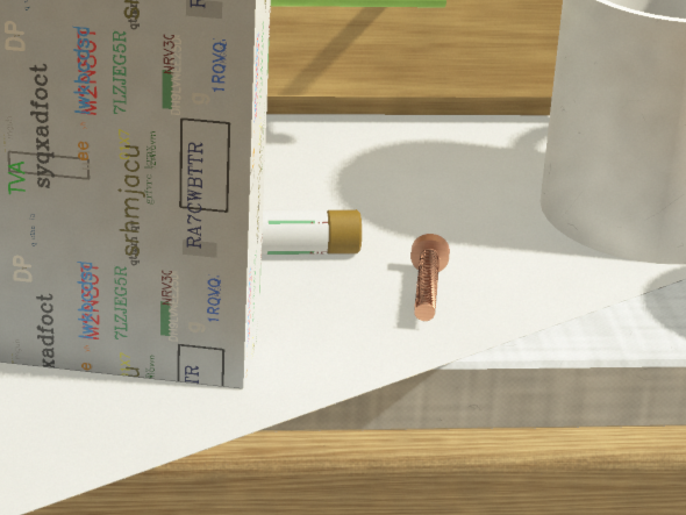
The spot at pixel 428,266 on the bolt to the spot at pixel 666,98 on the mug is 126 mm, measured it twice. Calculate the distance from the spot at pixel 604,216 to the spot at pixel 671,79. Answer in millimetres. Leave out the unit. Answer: 75
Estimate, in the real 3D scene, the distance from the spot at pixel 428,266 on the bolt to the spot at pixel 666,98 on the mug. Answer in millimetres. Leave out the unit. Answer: 126
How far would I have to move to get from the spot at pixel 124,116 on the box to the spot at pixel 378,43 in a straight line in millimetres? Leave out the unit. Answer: 276
